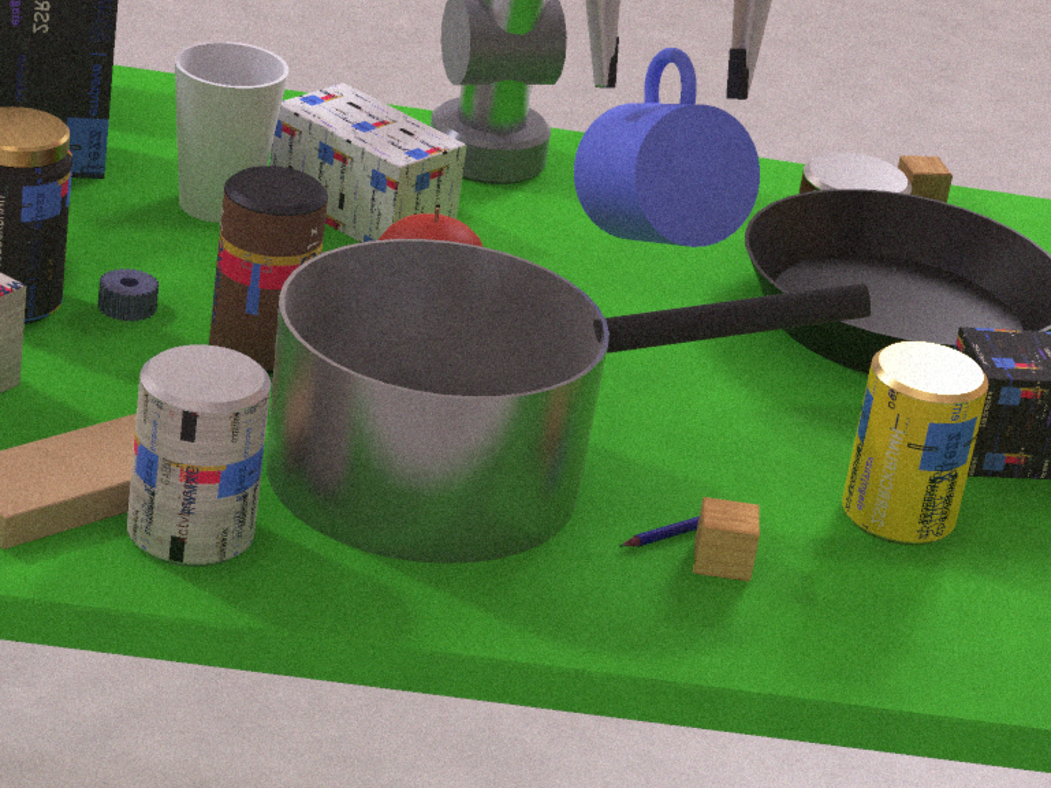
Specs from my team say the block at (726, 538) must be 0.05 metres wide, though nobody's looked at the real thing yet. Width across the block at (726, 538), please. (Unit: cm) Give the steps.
Depth: about 174.2 cm
Edge pixels: (695, 534), (757, 543)
Apparent span = sqrt((757 - 695)^2 + (543 - 534)^2) = 63 px
Focal length: about 2900 px
Actual span = depth * apparent span / focal length = 174.2 * 63 / 2900 = 3.8 cm
